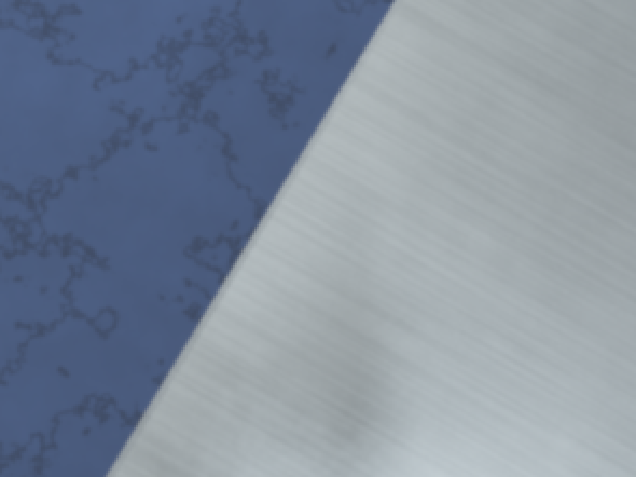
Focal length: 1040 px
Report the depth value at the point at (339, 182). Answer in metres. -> ~0.275 m
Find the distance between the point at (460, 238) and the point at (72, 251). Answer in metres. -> ~0.876 m
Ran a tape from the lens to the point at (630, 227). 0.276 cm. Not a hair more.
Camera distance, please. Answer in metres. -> Roughly 0.276 m. The 0.276 cm figure must have the wrong number or unit.
